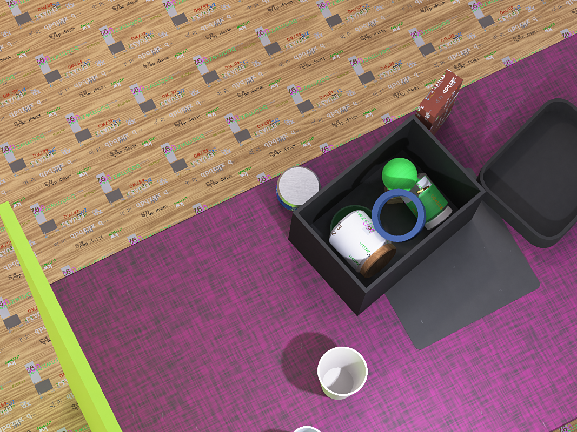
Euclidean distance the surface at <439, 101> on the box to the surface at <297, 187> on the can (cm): 32
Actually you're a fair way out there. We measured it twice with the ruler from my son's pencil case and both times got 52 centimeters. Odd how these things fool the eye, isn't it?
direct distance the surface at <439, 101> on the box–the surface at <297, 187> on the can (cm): 52
